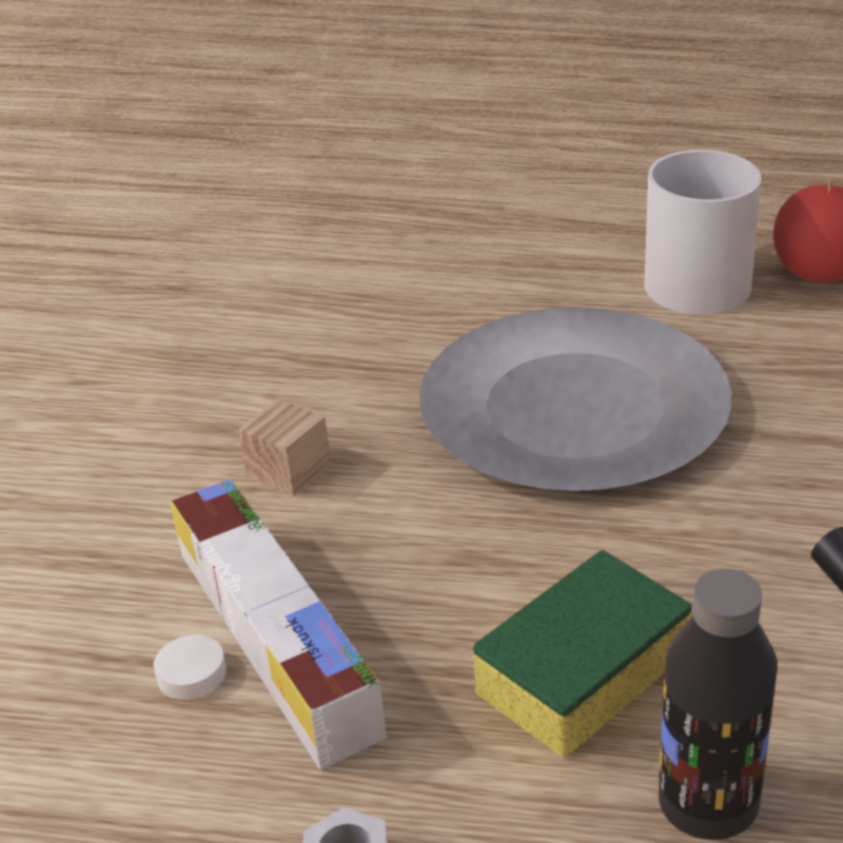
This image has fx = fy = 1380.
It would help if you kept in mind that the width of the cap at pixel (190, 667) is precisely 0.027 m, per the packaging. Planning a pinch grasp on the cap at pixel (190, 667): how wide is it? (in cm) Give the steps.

Actual span = 2.7 cm, as given
There's nothing to calculate: the width is 2.7 cm.
